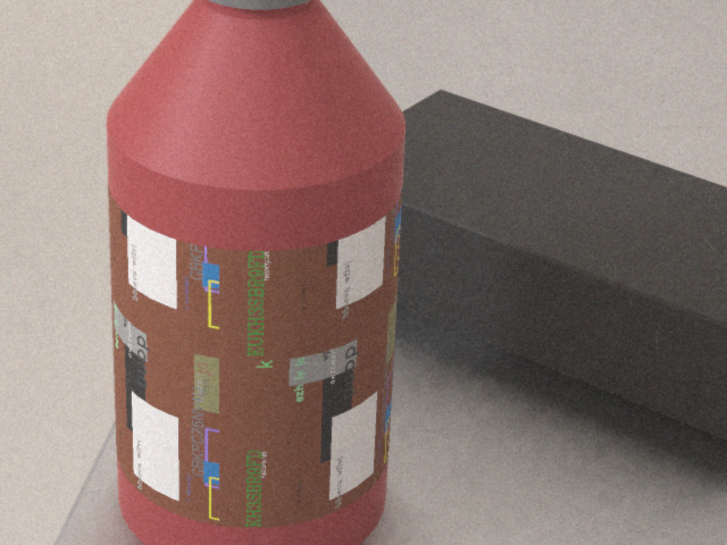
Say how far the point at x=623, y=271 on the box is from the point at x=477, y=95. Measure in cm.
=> 18.8 cm
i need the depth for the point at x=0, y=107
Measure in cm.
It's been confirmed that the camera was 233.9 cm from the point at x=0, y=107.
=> 233.9 cm
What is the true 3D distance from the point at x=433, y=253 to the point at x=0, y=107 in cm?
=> 182 cm
